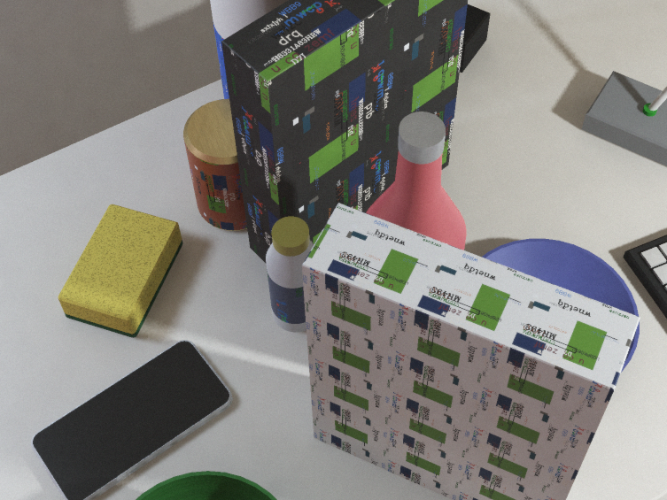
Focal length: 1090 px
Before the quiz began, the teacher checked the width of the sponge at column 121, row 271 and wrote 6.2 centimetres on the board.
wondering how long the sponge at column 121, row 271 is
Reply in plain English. It's 9.1 centimetres long.
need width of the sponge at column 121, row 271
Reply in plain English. The stated value is 6.2 centimetres.
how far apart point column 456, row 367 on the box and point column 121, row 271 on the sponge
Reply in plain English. 30.5 centimetres
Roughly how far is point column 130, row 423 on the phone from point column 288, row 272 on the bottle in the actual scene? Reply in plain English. 14.9 centimetres
